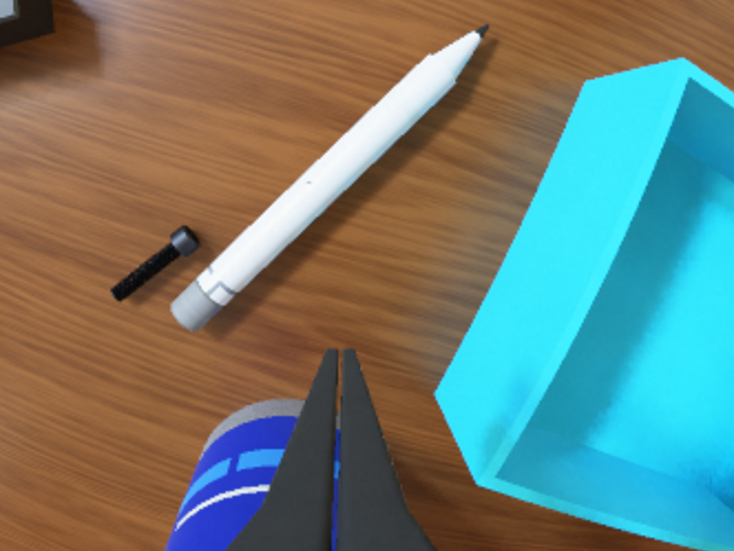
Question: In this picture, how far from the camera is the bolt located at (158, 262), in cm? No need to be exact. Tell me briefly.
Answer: 19 cm.

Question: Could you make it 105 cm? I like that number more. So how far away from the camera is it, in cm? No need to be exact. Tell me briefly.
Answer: Its depth is about 19 cm.

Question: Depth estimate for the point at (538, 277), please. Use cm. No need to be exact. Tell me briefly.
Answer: I'd say 18 cm.

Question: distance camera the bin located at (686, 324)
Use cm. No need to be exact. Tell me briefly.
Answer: 22 cm or so.

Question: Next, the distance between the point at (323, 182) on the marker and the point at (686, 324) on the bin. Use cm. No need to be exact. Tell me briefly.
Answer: Straight line: 15 cm.

